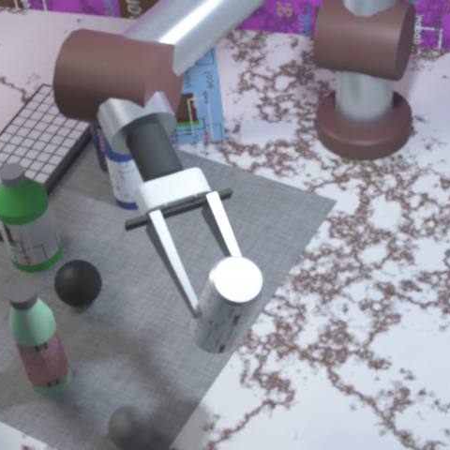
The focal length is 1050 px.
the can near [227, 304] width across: 5 centimetres
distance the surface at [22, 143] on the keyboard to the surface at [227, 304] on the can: 62 centimetres
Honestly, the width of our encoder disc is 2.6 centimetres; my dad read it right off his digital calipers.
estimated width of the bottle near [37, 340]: 5 centimetres
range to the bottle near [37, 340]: 114 centimetres
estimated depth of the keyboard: 150 centimetres
